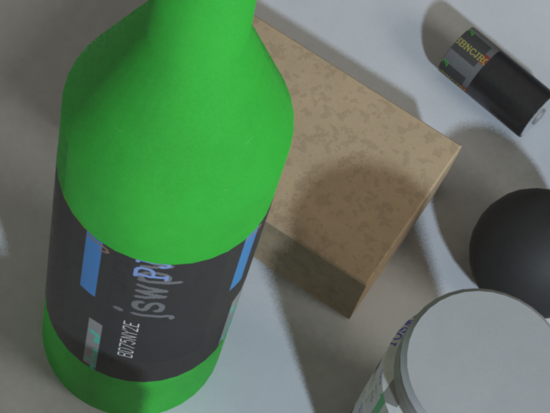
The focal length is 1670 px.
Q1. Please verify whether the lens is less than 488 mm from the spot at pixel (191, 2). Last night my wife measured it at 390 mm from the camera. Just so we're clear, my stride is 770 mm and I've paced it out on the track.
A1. Yes

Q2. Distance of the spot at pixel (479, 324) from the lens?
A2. 511 mm

